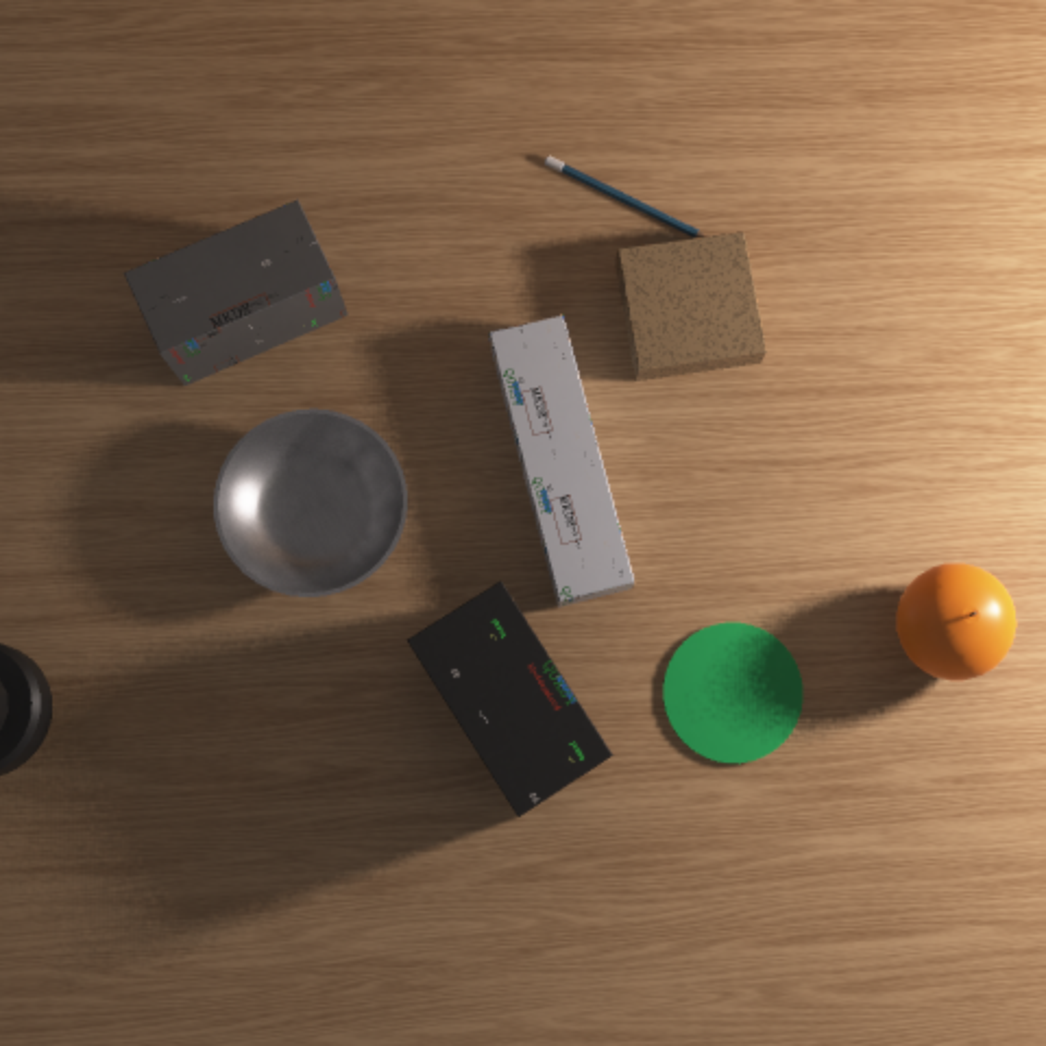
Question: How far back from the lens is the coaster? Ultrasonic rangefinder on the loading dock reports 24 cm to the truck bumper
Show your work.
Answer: Physical span ≈ 9.4 cm
Edges: (663, 692), (803, 692)
Apparent span = 803 - 663 = 140 px
Focal length ≈ 1580 px
Depth = focal length × physical span / apparent span = 1580 × 9.4 / 140 = 106.1 cm
